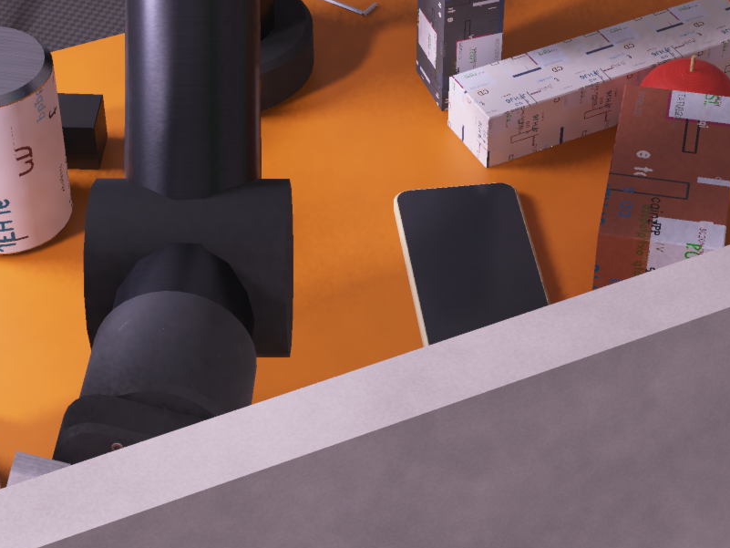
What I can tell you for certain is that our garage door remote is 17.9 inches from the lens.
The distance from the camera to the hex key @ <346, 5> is 50.3 inches.
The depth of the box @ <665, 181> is 40.2 inches.
